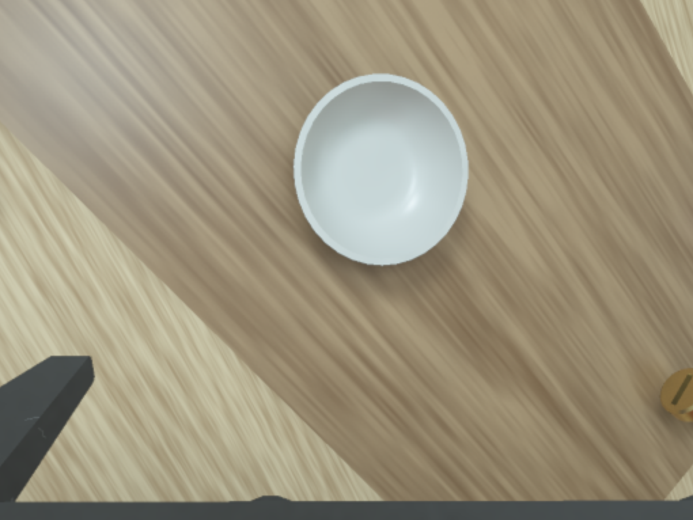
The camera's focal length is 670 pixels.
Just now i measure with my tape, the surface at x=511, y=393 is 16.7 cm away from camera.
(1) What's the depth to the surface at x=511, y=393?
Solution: 16.7 cm
